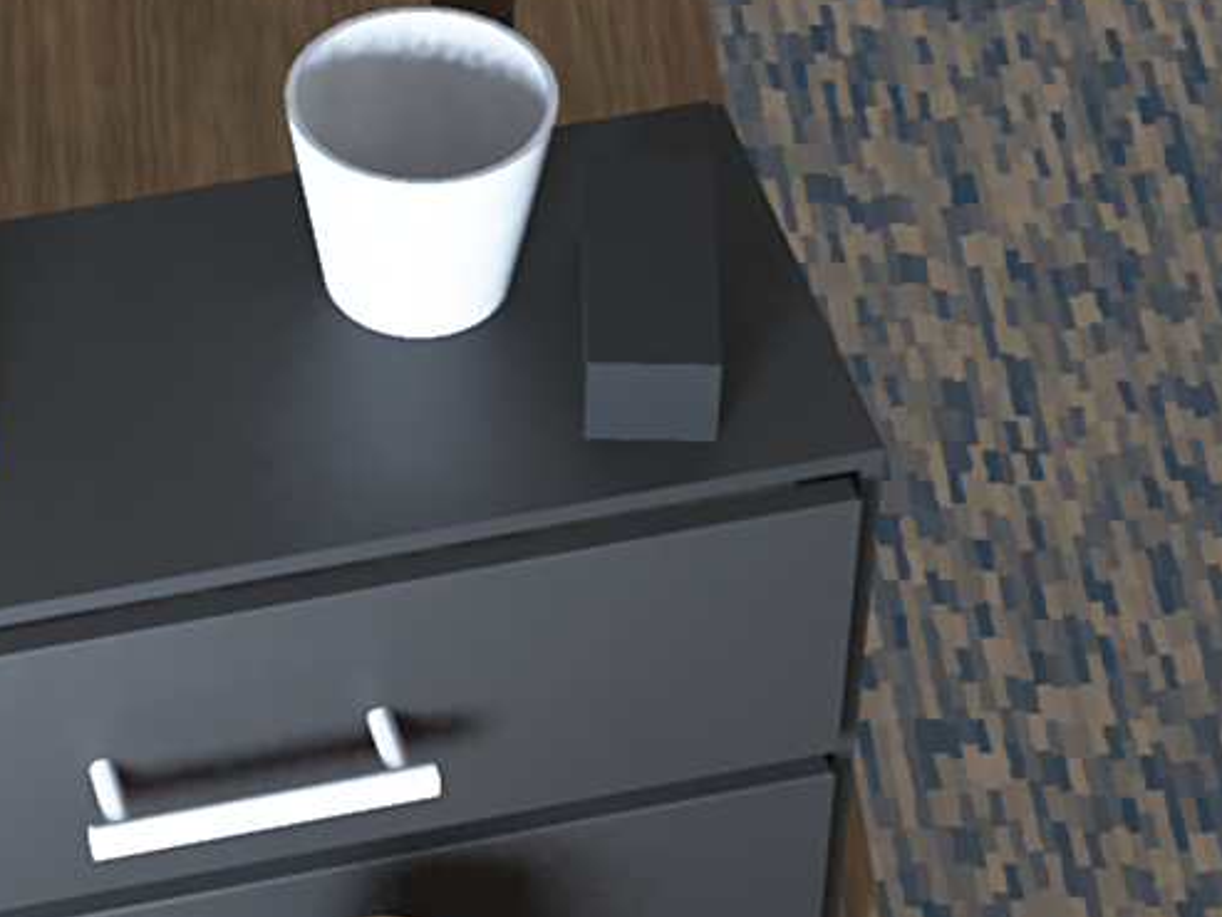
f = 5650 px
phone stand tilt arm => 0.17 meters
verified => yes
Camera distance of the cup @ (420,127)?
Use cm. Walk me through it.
Real span: about 7.8 cm
Opposite edges: (309, 195), (548, 141)
Span in pixels = sqrt((548 - 309)^2 + (195 - 141)^2) = 245 px
Depth = focal length * real span / span in pixels = 5650 * 7.8 / 245 = 179.9 cm
